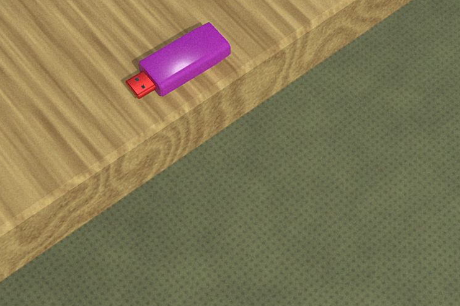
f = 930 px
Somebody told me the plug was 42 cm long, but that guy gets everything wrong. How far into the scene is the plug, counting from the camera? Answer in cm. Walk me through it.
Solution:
Actual span ≈ 3.6 cm
Endpoints: (131, 90), (222, 36)
Span in pixels = √((222 − 131)² + (90 − 36)²) = 106 px
Depth = focal length × actual span / span in pixels = 930 × 3.6 / 106 = 31.6 cm
